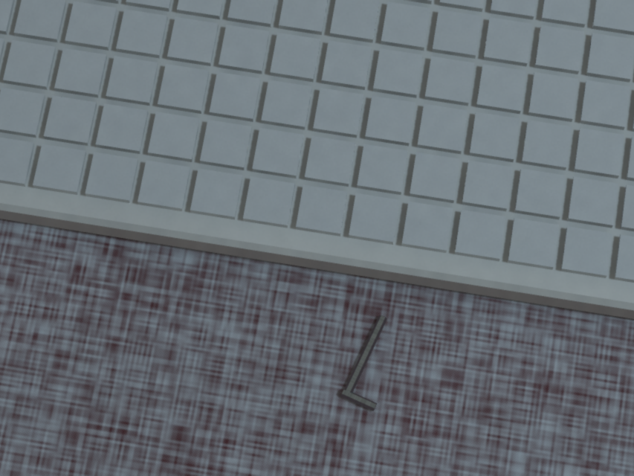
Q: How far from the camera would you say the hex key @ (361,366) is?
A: Around 0.697 m
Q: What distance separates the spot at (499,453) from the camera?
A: Around 0.69 m
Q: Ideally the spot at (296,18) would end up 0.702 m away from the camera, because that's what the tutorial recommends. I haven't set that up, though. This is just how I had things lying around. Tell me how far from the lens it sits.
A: Around 0.724 m
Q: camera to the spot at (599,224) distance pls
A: Around 0.702 m
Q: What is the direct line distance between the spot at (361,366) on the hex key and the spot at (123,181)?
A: Around 0.107 m
